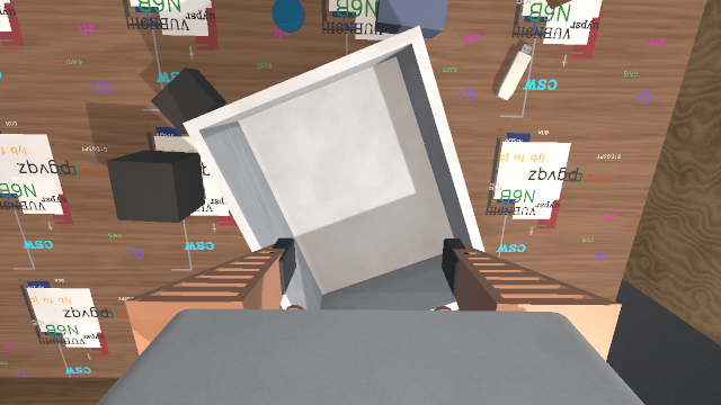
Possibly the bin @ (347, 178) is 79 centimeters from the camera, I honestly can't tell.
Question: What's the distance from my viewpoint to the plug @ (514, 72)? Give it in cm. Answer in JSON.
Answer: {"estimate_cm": 27.2}

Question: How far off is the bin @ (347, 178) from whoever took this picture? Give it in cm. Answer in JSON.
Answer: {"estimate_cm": 30.2}

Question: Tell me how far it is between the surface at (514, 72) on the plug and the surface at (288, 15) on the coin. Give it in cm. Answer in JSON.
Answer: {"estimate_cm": 18.9}

